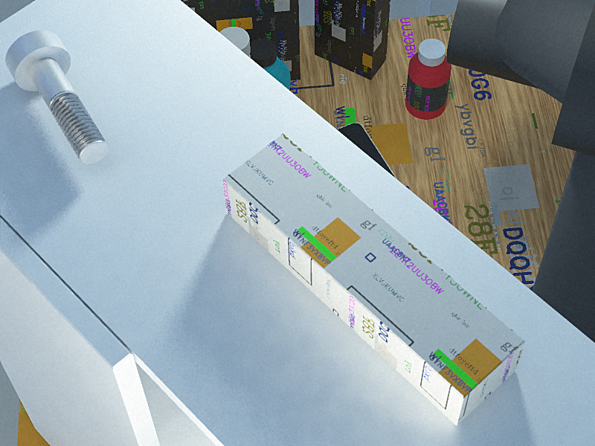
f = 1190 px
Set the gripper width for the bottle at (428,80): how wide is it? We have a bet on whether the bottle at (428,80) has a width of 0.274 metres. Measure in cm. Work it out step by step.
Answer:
Distance ≈ 135.7 cm
Endpoints: (408, 76), (448, 81)
Span in the image = sqrt((448 - 408)^2 + (81 - 76)^2) = 40 px
Physical span = distance * span in the image / focal length = 135.7 * 40 / 1190 = 4.6 cm
